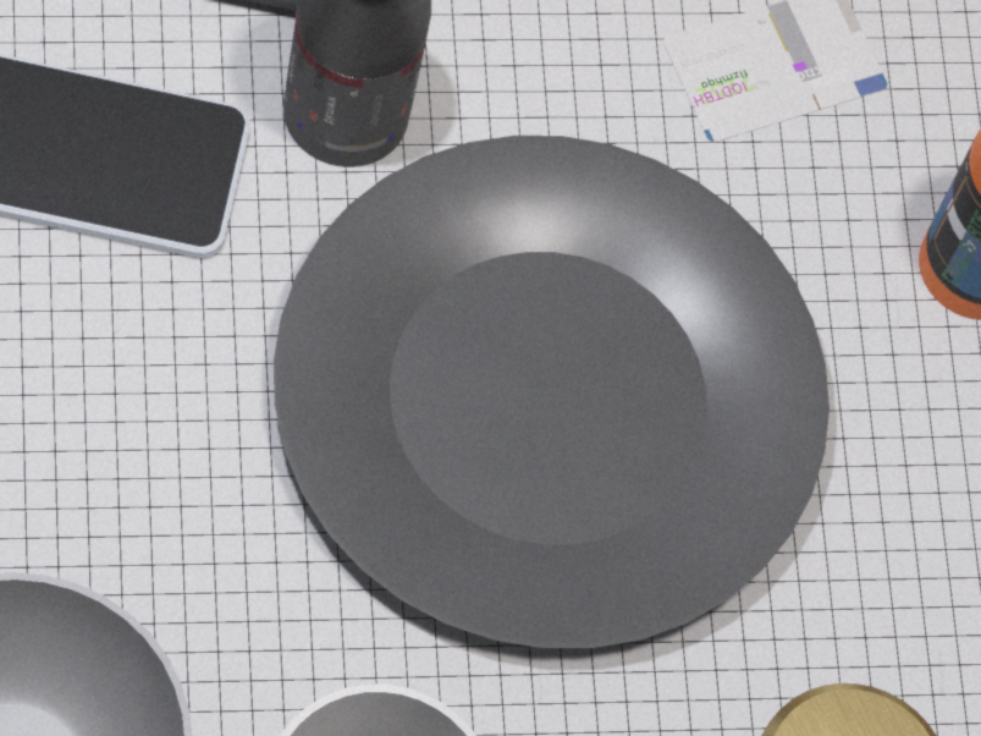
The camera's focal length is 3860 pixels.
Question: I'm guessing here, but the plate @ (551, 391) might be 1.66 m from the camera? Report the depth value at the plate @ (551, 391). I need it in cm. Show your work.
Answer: Physical size ≈ 23.0 cm
Endpoints: (274, 391), (827, 391)
Apparent size = 827 - 274 = 553 px
Distance = focal length * physical size / apparent size = 3860 * 23.0 / 553 = 160.5 cm
